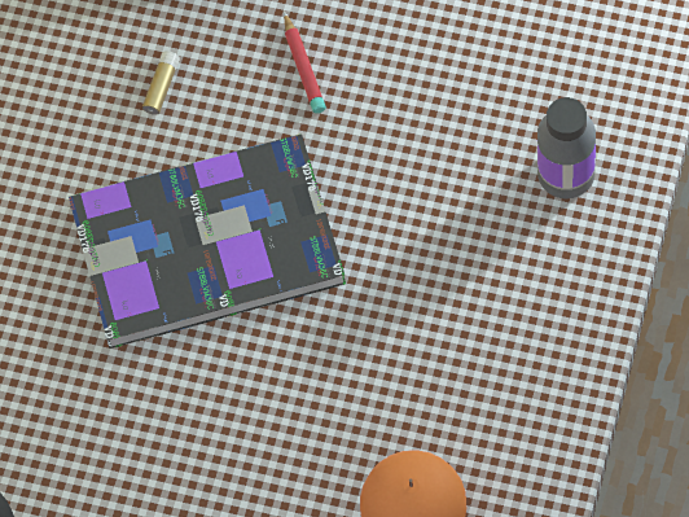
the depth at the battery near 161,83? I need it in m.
~2.58 metres
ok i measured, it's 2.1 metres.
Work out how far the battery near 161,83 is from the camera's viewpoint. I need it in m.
2.1 metres
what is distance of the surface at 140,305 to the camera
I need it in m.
~2.03 metres
